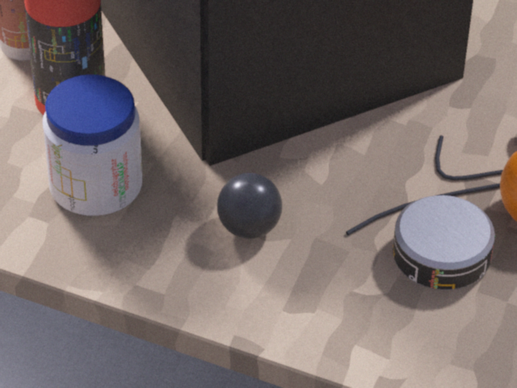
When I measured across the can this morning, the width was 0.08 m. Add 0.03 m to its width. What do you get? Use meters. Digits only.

0.11

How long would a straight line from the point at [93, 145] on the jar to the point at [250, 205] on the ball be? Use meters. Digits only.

0.14

